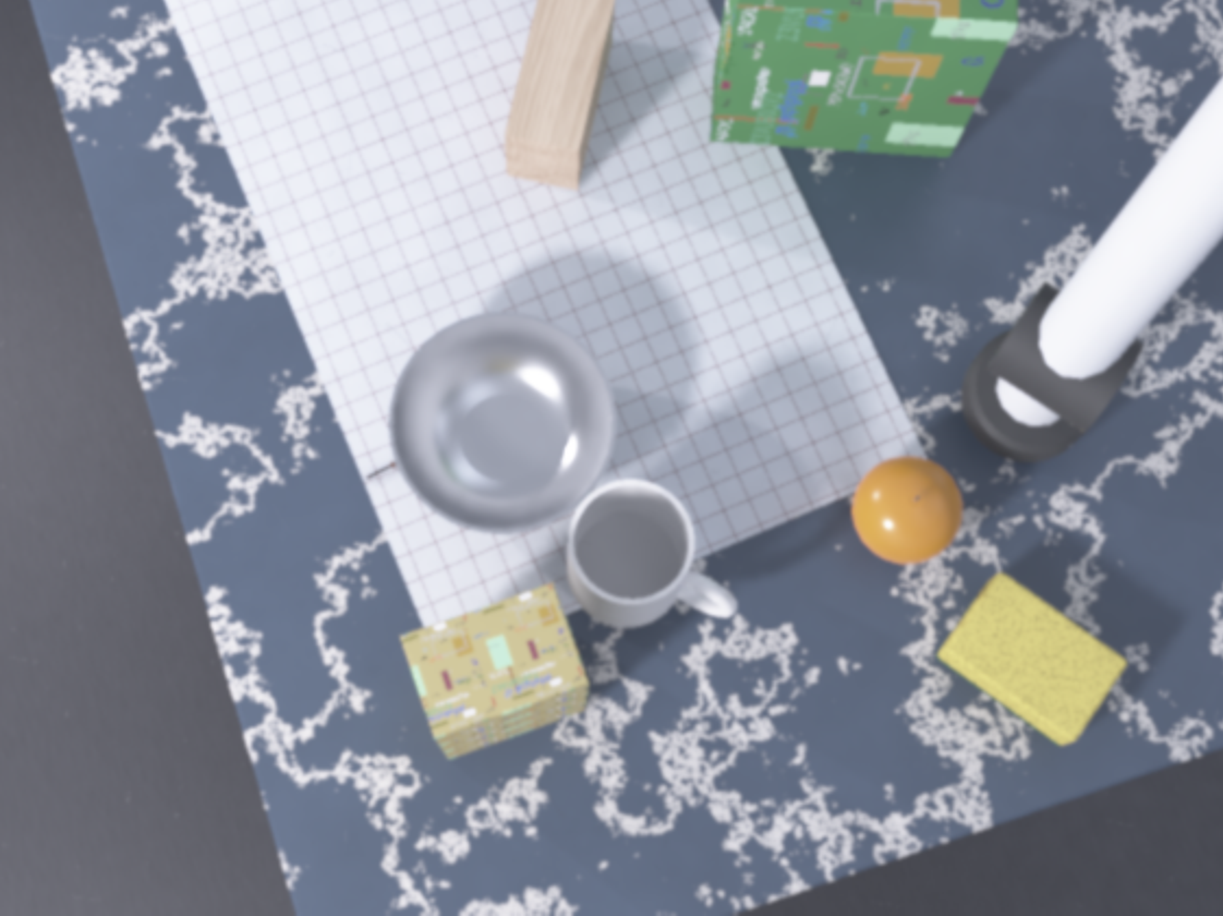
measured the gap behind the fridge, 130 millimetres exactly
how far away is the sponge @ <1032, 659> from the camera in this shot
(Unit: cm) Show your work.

Real size ≈ 6.7 cm
Endpoints: (1001, 702), (1063, 615)
Size in pixels = √((1063 − 1001)² + (702 − 615)²) = 107 px
Focal length ≈ 2140 px
Depth = focal length × real size ÷ size in pixels = 2140 × 6.7 ÷ 107 = 134.0 cm
